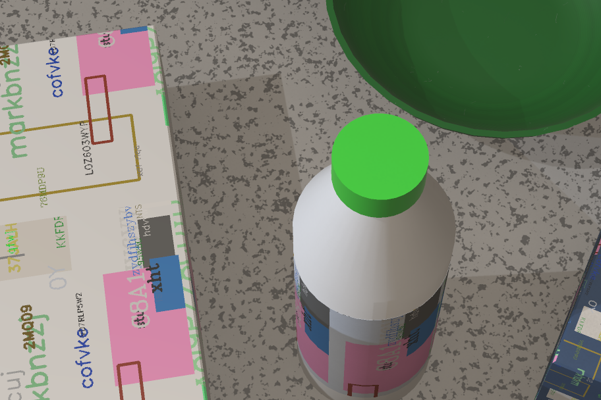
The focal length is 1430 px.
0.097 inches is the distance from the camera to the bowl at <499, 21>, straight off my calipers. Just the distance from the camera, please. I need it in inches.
Roughly 25.9 inches. The 0.097 inches figure must have the wrong number or unit.

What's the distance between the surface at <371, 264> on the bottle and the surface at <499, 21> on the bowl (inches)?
9 inches

